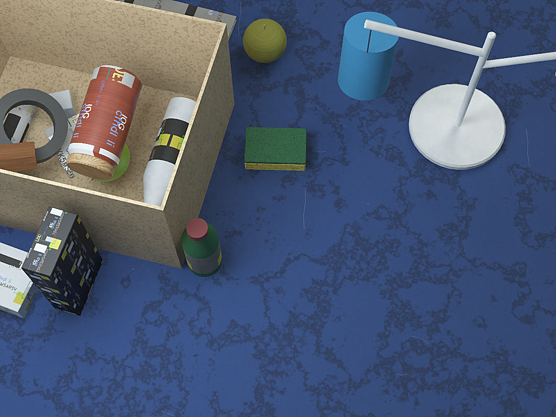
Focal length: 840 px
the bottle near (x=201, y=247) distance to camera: 118.3 cm
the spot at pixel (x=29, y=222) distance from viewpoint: 126.5 cm
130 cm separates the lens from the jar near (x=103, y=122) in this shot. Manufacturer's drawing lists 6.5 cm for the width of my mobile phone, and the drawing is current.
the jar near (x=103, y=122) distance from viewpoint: 130 cm
